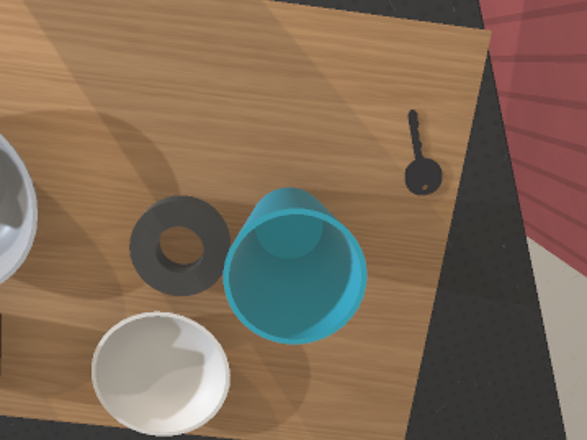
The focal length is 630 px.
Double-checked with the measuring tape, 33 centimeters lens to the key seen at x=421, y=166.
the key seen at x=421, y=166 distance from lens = 33 centimeters
